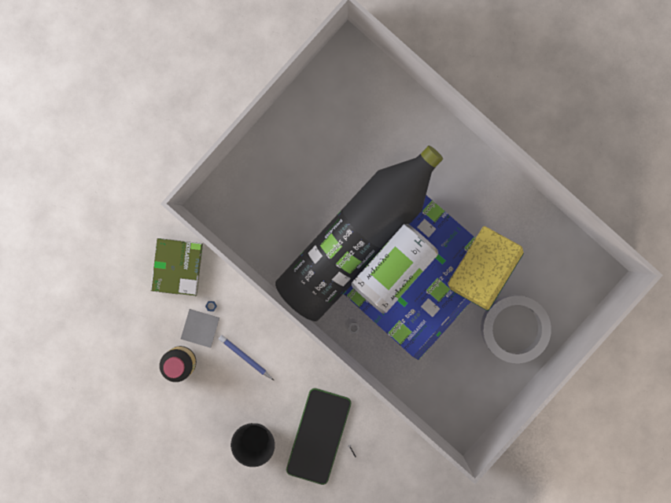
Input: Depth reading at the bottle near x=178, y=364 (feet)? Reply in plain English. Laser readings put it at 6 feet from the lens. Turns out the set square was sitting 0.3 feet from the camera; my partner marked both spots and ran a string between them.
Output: In camera coordinates, the bottle near x=178, y=364 has a depth of 6 feet.
